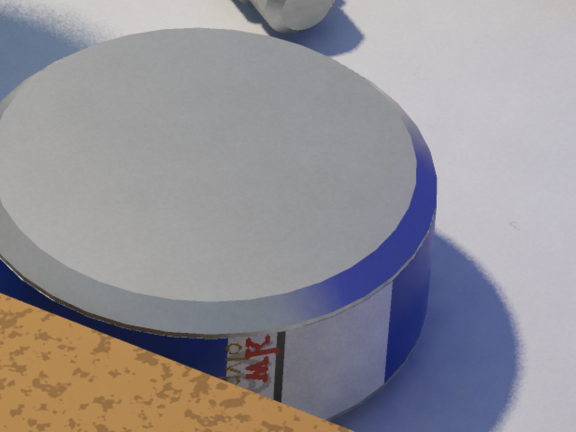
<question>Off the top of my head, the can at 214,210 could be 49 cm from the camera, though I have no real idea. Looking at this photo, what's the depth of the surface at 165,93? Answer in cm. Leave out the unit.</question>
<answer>70.1</answer>
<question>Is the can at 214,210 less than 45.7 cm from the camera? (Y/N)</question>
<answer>N.</answer>
